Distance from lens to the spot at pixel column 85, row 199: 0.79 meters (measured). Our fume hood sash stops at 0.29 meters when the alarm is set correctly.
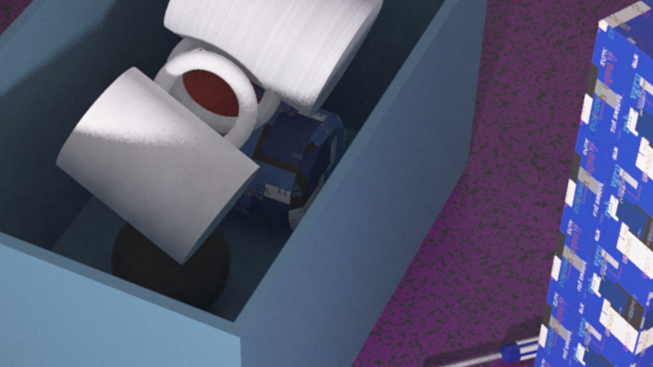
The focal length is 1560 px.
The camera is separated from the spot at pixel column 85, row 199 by 0.79 meters.
